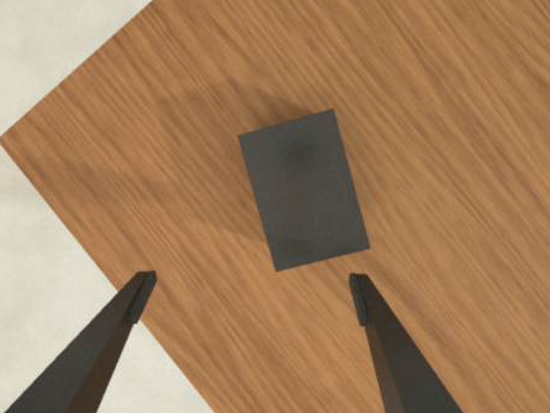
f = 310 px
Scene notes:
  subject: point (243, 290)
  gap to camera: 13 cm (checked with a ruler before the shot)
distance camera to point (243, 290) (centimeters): 13
